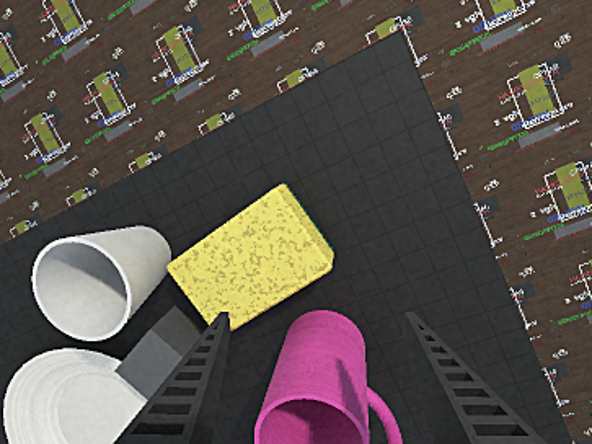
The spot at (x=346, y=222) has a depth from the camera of 28.5 cm.
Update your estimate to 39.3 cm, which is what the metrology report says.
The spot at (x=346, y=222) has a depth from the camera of 39.3 cm.
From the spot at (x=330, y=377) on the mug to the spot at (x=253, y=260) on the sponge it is 13 cm.
